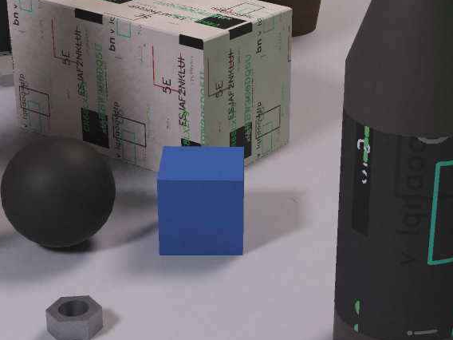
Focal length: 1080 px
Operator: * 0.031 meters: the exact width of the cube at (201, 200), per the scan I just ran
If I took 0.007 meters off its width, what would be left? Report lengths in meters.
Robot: That would be 0.024 meters.
